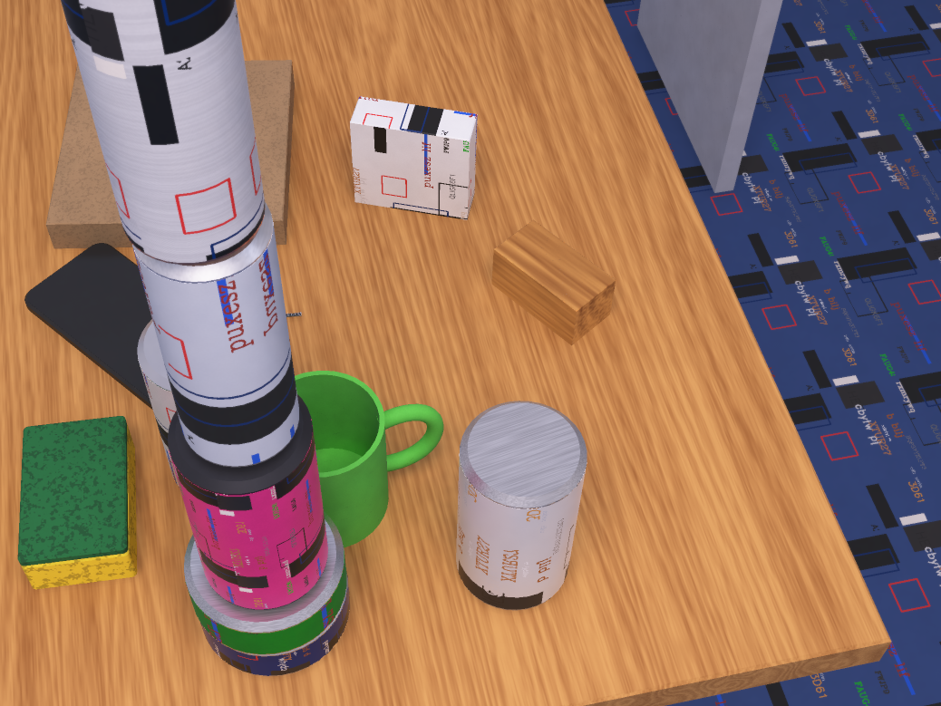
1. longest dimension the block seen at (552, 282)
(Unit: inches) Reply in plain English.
around 3.2 in
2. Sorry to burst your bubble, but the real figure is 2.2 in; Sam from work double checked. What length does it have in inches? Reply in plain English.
2.2 in end to end.
